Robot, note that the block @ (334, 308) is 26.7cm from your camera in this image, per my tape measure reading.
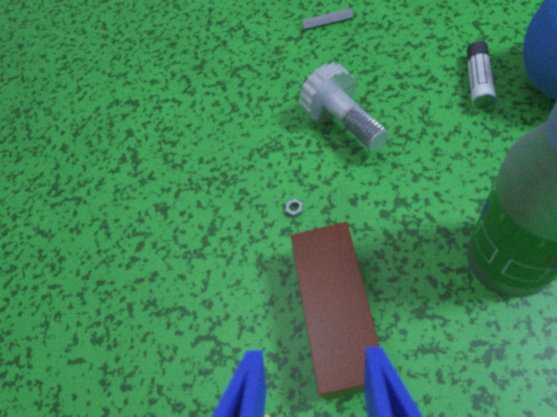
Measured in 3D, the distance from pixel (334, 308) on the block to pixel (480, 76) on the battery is 25.4cm.
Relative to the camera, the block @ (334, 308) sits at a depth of 26.7cm.
